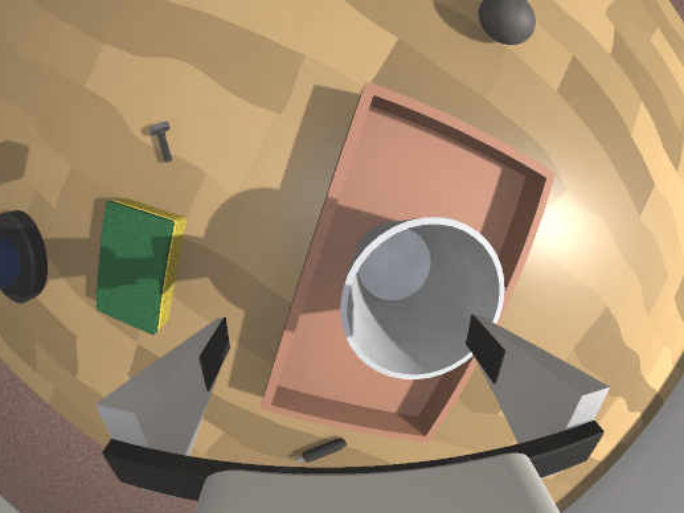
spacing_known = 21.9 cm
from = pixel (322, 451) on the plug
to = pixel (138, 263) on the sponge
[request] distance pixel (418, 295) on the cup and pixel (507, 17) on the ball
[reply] 20.4 cm
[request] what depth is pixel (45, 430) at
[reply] 97.5 cm
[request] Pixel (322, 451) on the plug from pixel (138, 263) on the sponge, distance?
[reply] 21.9 cm
